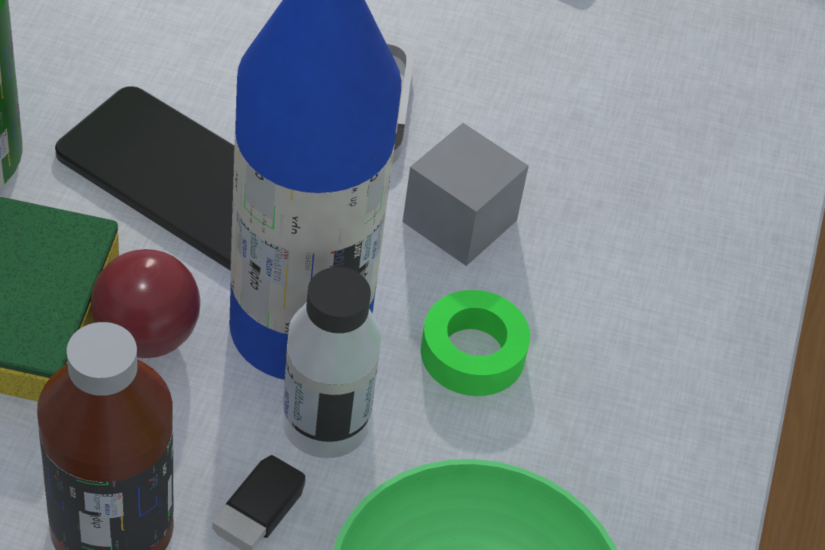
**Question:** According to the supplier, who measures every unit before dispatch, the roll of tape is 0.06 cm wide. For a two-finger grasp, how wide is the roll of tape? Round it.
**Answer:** Roughly 0.06m. The 0.06 cm figure must have the wrong number or unit.

